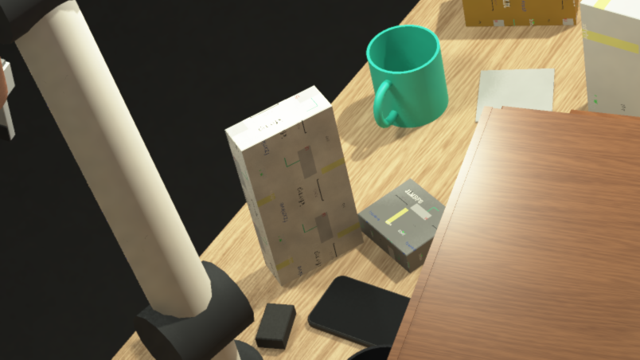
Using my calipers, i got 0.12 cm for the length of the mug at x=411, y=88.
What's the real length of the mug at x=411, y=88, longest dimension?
Roughly 0.12 metres. The 0.12 cm figure must have the wrong number or unit.

